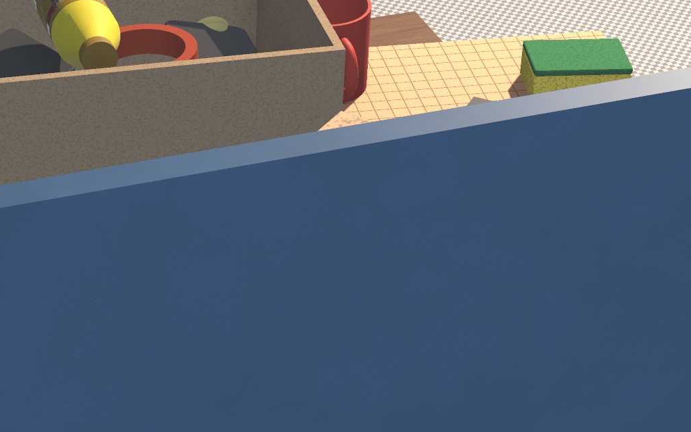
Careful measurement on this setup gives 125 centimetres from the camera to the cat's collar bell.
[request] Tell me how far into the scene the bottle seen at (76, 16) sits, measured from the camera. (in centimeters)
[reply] 199 centimetres
